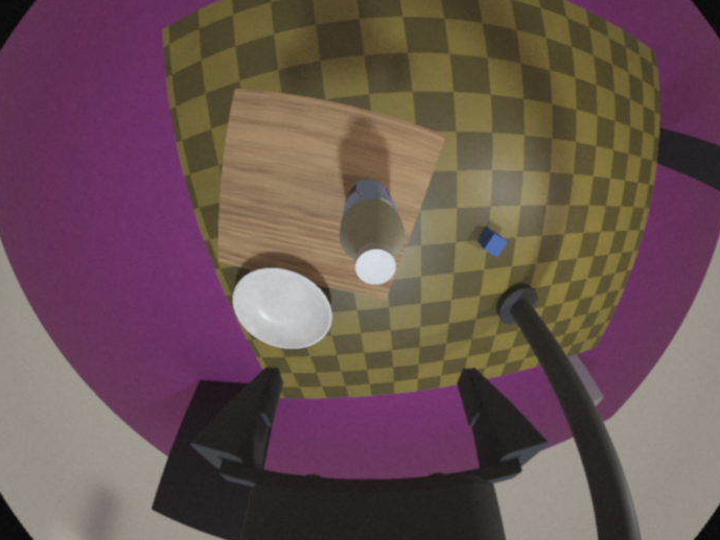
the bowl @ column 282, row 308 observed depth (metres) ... 0.46
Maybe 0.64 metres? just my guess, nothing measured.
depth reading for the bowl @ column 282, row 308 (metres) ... 0.46
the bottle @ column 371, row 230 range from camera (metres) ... 0.22
